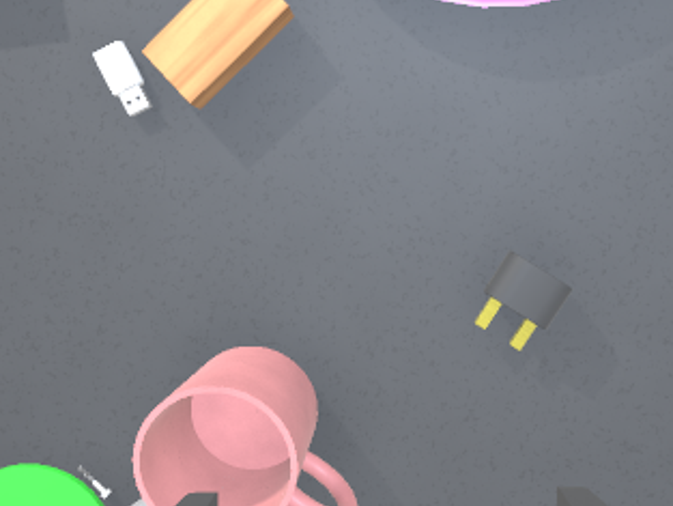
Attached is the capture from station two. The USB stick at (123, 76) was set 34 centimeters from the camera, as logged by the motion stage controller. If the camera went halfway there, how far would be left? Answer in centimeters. 17 centimeters.
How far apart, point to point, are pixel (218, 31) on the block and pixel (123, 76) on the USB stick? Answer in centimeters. Approx. 6 centimeters.
